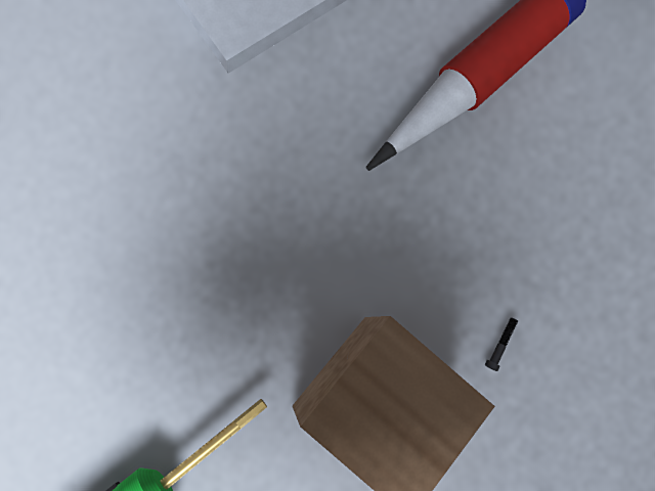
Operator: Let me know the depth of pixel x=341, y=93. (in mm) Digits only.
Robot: 197
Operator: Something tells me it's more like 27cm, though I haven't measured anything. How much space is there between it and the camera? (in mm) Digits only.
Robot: 197
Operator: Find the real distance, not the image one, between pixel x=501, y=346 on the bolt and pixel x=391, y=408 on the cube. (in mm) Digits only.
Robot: 58
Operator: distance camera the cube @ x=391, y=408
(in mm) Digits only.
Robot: 148
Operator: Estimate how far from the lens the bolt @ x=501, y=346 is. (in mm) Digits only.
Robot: 188
